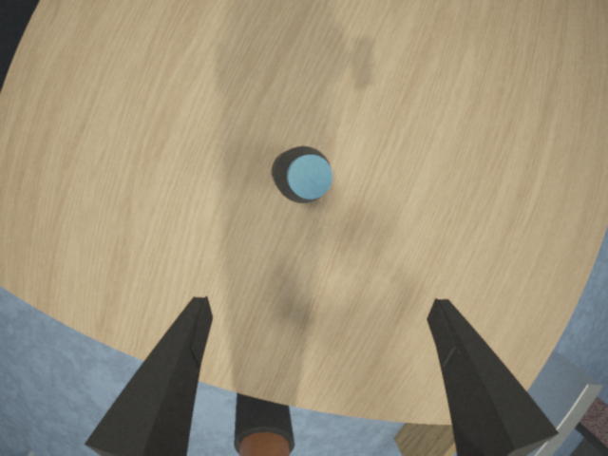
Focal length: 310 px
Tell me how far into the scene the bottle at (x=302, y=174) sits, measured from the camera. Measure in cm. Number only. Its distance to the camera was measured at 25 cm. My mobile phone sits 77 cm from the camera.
25
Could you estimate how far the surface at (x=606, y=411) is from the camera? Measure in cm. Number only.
128.6
